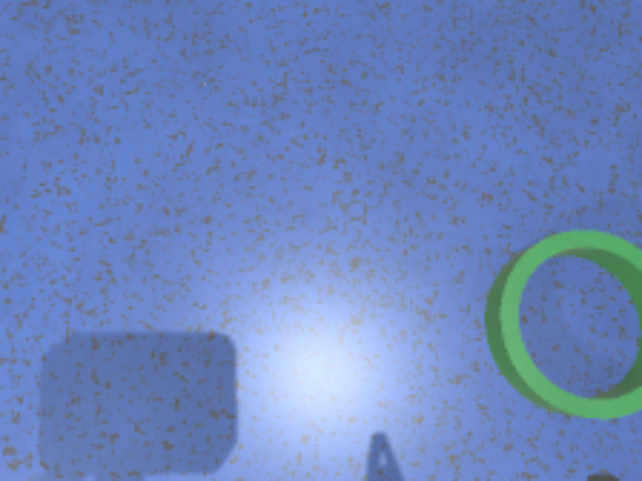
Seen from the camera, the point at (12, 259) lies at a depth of 13.2 in.
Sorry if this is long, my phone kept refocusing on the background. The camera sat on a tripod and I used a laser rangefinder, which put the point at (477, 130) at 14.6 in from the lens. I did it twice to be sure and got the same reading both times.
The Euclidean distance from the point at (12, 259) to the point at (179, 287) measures 3.4 in.
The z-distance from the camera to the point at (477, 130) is 14.6 in.
